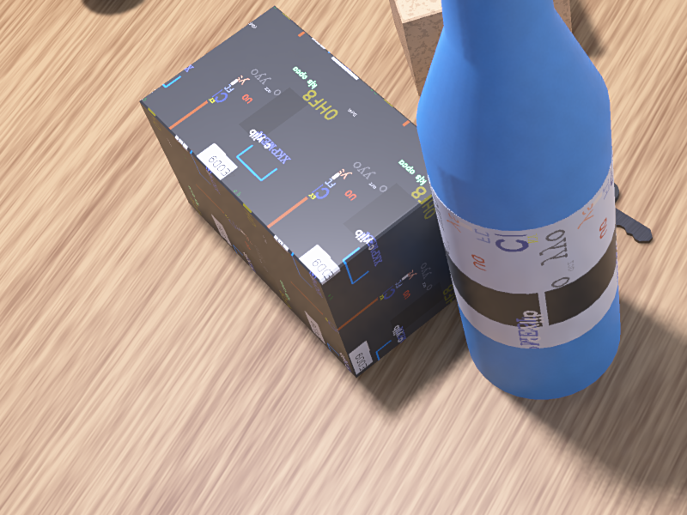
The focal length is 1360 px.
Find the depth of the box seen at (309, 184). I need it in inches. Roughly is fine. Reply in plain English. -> Measured from the camera, the box seen at (309, 184) is 20 inches away.
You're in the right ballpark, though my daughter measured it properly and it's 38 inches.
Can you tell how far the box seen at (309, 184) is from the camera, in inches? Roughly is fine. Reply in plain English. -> The box seen at (309, 184) sits 38 inches from the camera.
